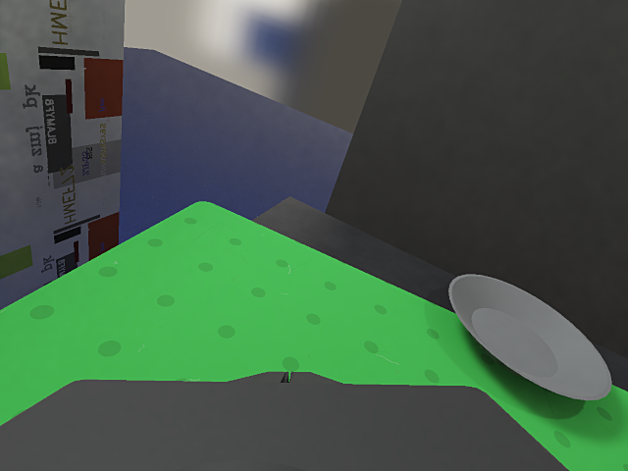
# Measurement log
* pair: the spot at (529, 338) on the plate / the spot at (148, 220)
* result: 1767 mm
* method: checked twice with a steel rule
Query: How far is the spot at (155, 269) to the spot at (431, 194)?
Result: 508 mm.
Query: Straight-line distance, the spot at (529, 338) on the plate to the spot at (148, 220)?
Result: 1767 mm.
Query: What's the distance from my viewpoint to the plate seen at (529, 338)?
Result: 331 mm.
